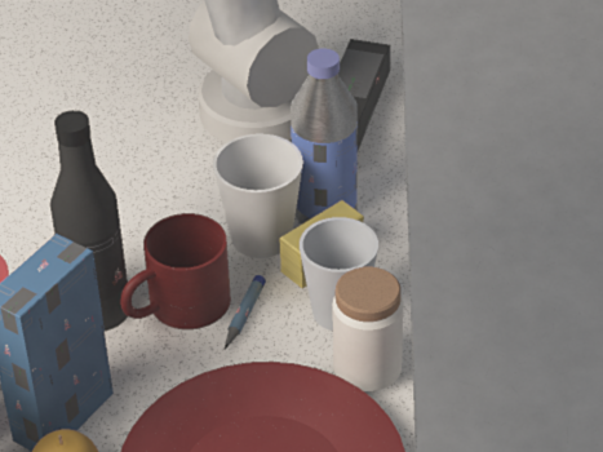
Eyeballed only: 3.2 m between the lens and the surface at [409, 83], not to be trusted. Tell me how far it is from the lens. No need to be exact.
roughly 3.1 m
